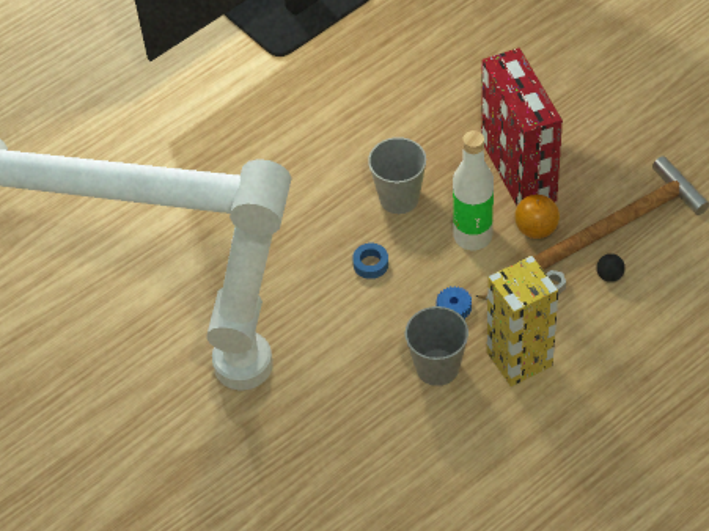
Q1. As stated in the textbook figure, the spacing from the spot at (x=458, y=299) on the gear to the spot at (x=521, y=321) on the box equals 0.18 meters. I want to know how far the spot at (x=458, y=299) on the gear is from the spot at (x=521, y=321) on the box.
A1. 0.18 meters

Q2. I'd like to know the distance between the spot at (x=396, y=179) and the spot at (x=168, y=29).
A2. 0.37 meters

